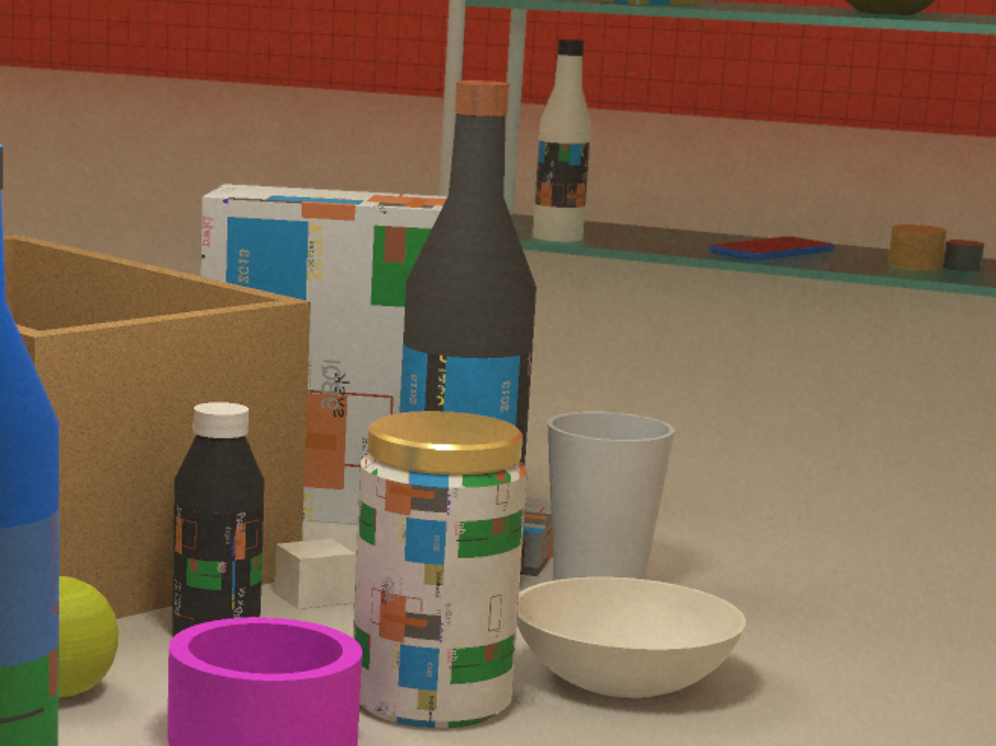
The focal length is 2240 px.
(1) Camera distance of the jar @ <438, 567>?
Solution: 1104 mm
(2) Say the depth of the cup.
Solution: 1304 mm
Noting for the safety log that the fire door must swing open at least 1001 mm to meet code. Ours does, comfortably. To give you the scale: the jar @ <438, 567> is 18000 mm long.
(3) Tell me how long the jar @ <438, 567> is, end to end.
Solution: About 161 mm, going by the photo. Is 18000 mm a typo?
